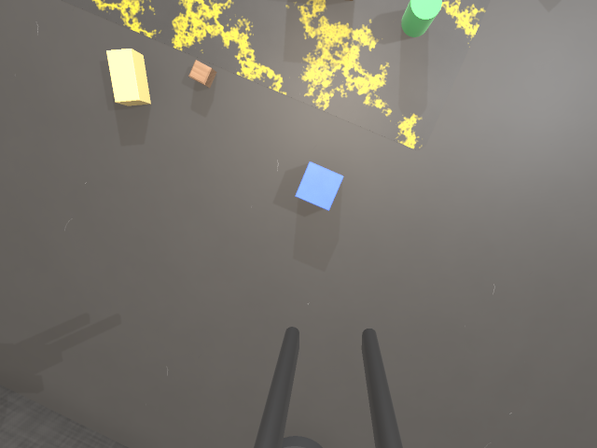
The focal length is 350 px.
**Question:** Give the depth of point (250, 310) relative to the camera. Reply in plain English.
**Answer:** The depth of point (250, 310) is 451 mm.

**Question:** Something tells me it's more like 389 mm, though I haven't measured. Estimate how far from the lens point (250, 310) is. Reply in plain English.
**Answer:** The distance between the lens and point (250, 310) is 451 mm.

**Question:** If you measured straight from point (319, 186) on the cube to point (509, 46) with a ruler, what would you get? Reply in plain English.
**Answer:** The 3D distance between point (319, 186) on the cube and point (509, 46) comes to 259 mm.

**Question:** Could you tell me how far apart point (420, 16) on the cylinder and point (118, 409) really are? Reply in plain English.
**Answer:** Point (420, 16) on the cylinder and point (118, 409) are 589 mm apart.

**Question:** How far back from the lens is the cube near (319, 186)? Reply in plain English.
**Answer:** The distance between the lens and the cube near (319, 186) is 376 mm.

